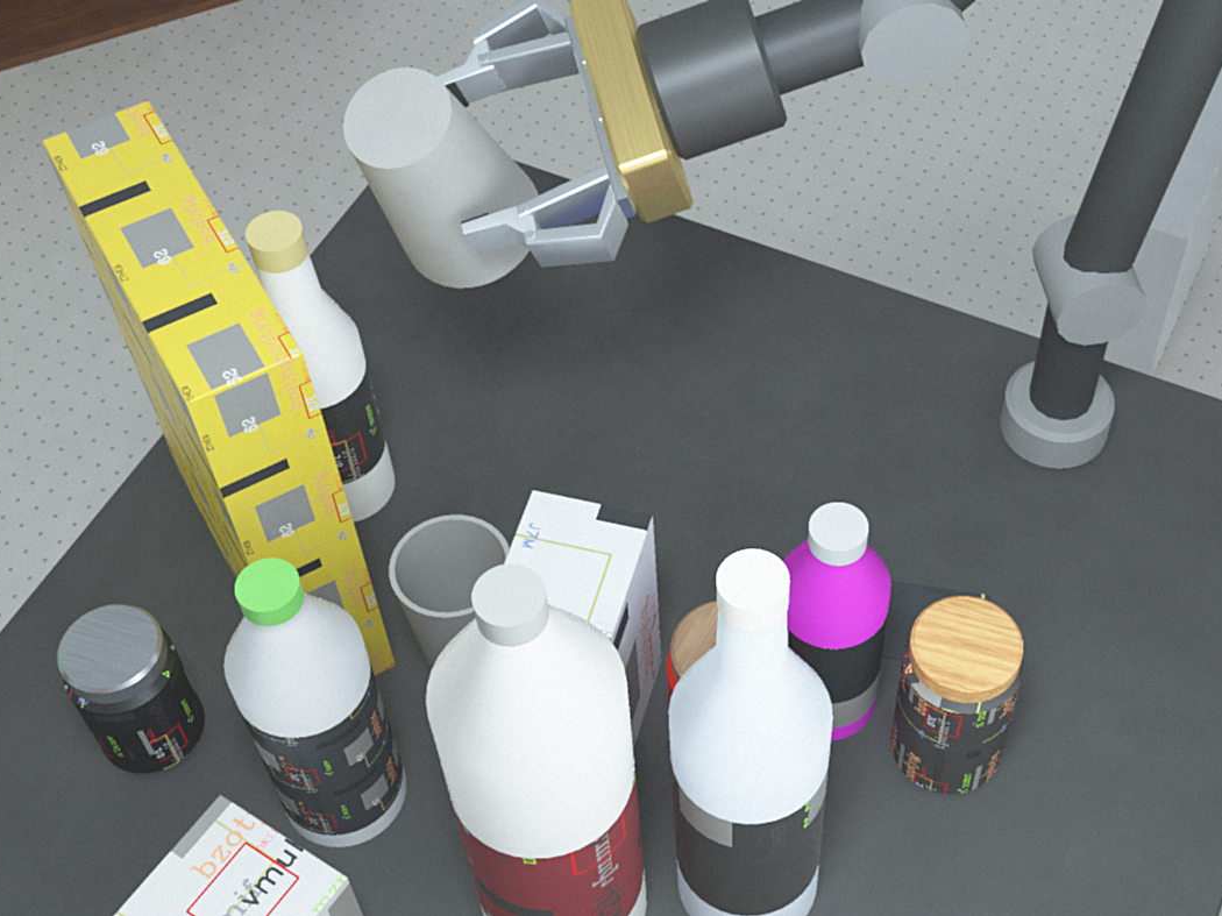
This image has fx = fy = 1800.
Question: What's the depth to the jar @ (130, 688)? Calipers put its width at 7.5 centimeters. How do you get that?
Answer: Actual size ≈ 7.5 cm (given)
Edge pixels: (80, 713), (182, 662)
Apparent size = √((182 - 80)² + (713 - 662)²) = 114 px
Distance from the camera = focal length · actual size / apparent size = 1800 · 7.5 / 114 = 118.4 cm
